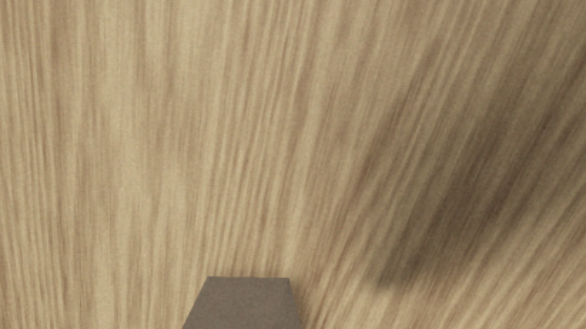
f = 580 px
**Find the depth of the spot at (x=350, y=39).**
5.2 inches

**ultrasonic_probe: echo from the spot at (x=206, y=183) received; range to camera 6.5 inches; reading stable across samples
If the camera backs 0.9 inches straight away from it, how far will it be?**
7.4 inches

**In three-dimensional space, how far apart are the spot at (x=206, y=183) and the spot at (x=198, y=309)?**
1.6 inches

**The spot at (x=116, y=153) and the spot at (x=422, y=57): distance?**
3.5 inches

